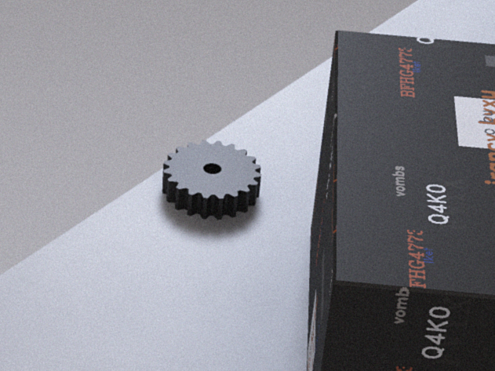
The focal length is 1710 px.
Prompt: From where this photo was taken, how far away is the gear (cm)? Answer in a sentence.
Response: Measured from the camera, the gear is 57.6 cm away.

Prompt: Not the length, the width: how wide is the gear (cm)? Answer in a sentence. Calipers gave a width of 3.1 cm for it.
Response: Measured across, the gear comes to 3.1 cm.

